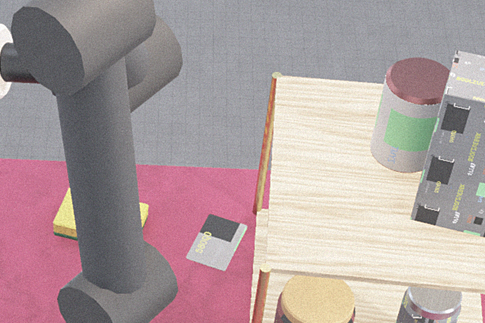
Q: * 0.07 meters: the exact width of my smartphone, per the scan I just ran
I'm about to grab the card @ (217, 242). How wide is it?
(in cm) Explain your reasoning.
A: Distance from the camera ≈ 173.6 cm
Edges: (198, 233), (234, 251)
Size in pixels = √((234 − 198)² + (251 − 233)²) = 40 px
Focal length ≈ 1340 px
Actual size = distance from the camera × size in pixels / focal length = 173.6 × 40 / 1340 = 5.2 cm
